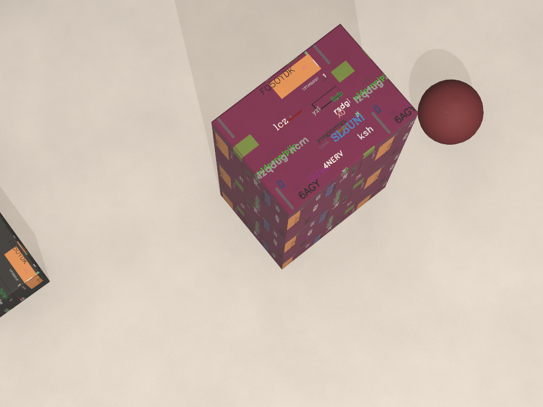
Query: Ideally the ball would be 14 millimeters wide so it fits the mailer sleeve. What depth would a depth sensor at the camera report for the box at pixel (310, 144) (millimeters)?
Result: 599
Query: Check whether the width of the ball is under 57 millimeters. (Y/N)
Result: Y
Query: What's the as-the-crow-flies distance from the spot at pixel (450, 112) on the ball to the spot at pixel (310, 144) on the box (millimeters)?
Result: 164
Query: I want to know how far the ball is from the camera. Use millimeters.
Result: 730
